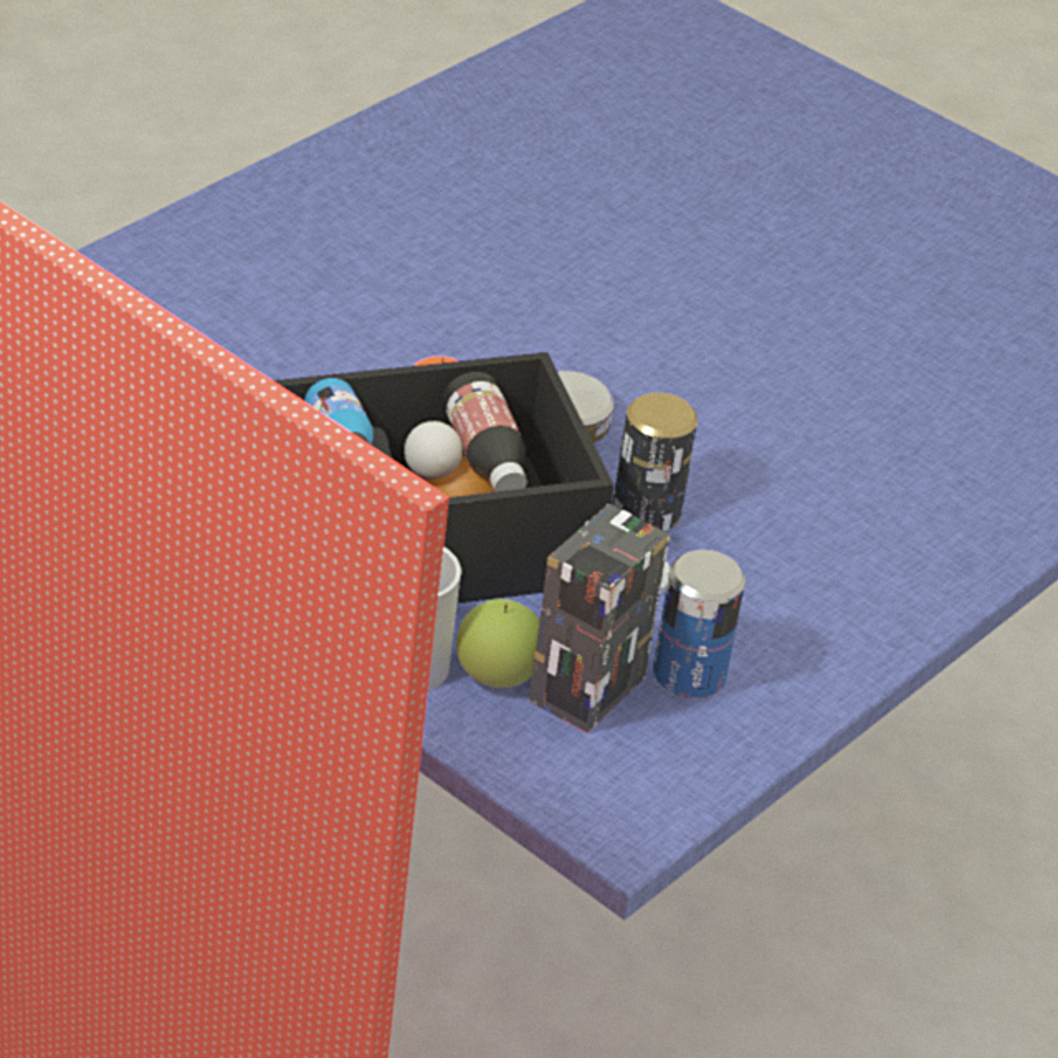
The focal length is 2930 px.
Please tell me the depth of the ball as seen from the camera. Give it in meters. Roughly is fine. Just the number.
2.6
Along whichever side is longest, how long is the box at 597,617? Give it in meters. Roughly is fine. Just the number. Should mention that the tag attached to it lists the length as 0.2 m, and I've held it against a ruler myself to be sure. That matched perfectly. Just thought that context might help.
0.2
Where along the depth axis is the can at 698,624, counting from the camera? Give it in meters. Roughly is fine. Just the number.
2.6
